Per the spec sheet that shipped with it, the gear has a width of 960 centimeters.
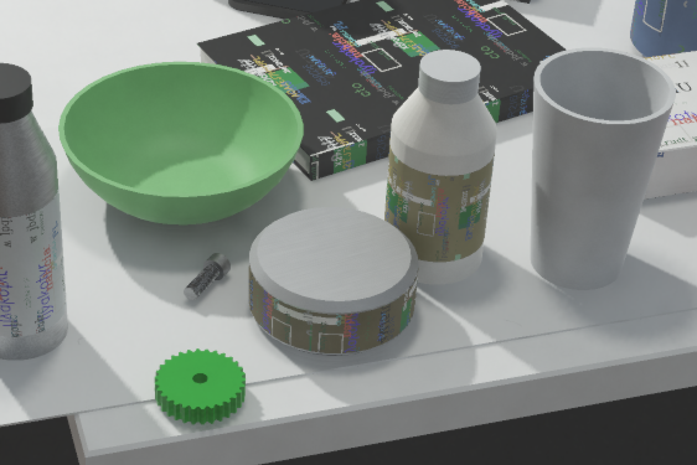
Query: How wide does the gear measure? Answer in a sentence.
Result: That 960 centimeters doesn't fit this picture. I'd estimate 4.2 centimeters.
